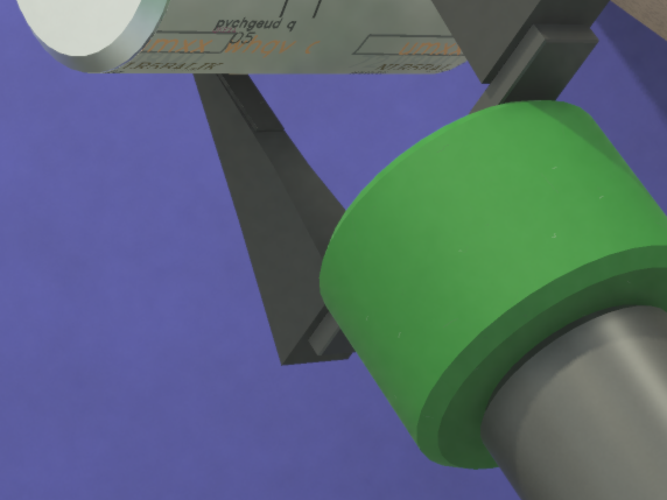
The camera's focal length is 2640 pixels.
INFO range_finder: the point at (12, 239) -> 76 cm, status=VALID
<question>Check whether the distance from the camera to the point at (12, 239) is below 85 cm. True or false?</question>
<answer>True</answer>
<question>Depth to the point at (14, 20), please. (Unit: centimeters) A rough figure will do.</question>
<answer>76 cm</answer>
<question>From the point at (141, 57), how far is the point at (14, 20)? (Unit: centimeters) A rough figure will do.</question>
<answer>26 cm</answer>
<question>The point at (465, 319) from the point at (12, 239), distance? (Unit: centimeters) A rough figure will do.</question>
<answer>31 cm</answer>
